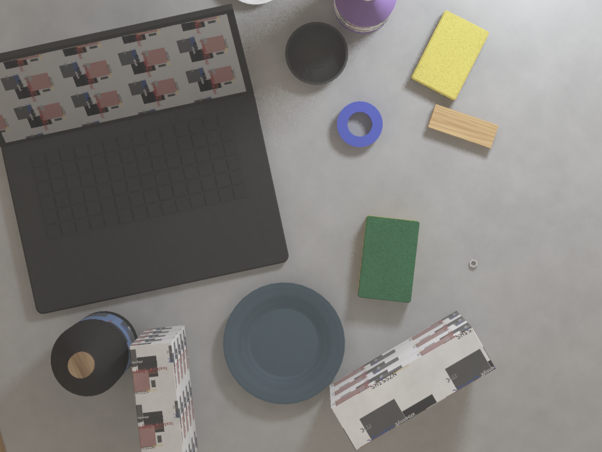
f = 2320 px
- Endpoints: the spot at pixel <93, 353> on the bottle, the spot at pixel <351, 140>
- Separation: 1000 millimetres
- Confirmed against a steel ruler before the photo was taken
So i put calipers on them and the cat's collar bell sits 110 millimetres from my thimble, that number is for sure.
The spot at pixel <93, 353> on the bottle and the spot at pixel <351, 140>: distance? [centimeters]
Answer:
100 centimeters
